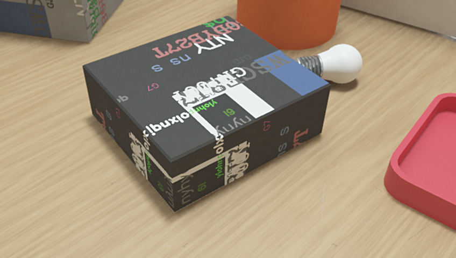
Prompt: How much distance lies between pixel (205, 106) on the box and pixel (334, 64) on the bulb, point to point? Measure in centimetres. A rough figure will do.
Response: 8 cm

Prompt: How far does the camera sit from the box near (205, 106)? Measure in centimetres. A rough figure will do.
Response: 19 cm

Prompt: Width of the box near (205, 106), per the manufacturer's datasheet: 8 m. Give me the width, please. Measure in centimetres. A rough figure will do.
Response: It looks closer to 8 cm, so I'd double-check that 8 m.

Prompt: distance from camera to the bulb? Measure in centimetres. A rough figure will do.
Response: 24 cm

